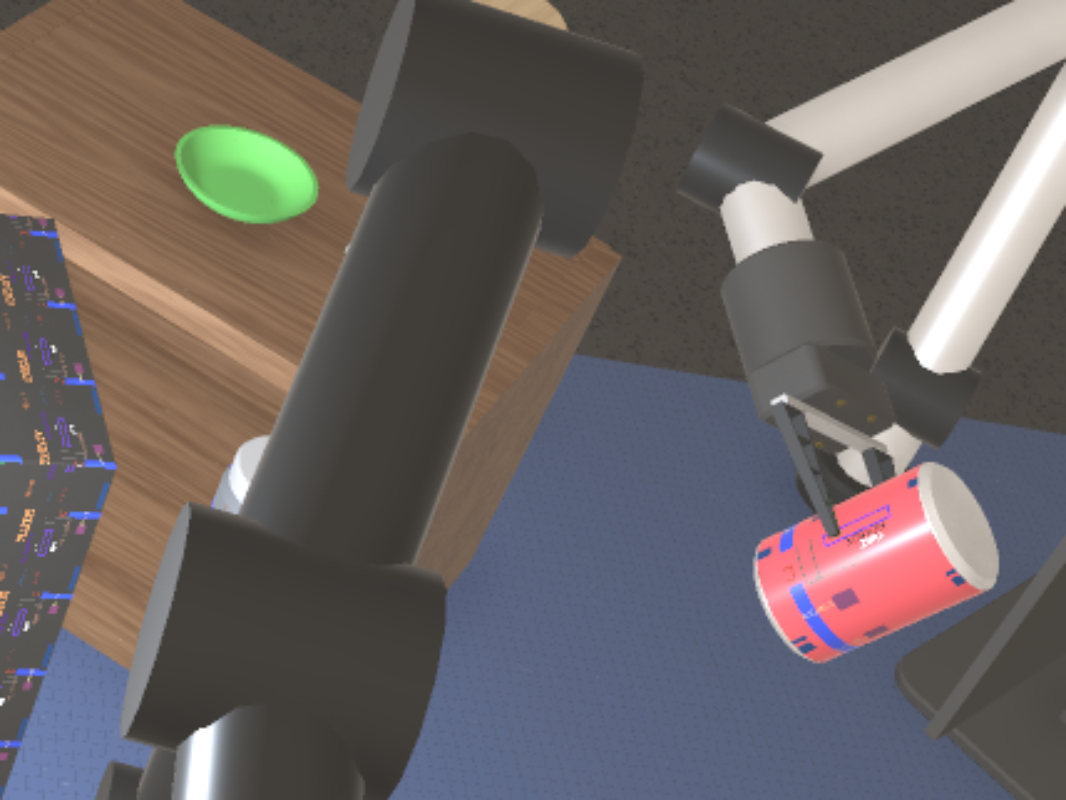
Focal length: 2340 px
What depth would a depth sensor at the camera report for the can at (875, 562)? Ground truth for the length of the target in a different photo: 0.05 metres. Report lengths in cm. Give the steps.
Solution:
True span ≈ 12.5 cm
Edge pixels: (767, 609), (983, 514)
Apparent span = √((983 - 767)² + (609 - 514)²) = 236 px
Distance from the camera = focal length · true span / apparent span = 2340 · 12.5 / 236 = 123.9 cm
